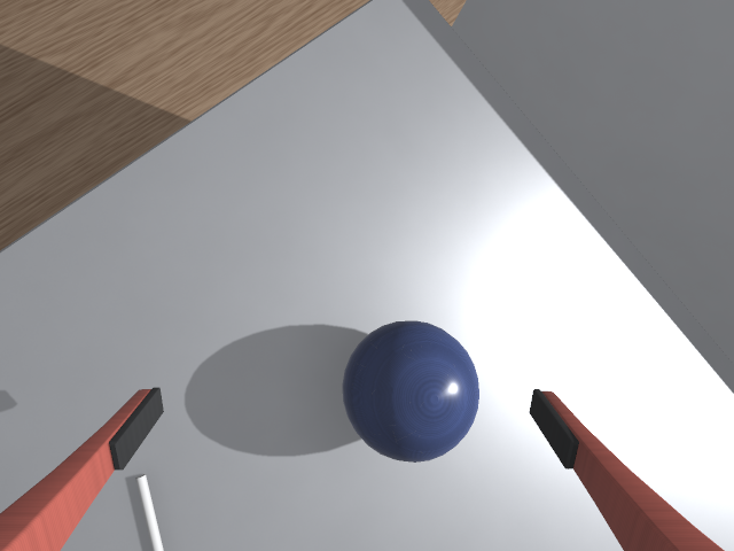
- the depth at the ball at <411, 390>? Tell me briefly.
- About 17.1 centimeters from the camera.
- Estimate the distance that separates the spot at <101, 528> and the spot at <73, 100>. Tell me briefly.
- roughly 107.2 centimeters
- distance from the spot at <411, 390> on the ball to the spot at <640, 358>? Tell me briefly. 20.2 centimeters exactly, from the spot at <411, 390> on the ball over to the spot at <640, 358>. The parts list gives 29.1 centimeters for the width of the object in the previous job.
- 20.2 centimeters
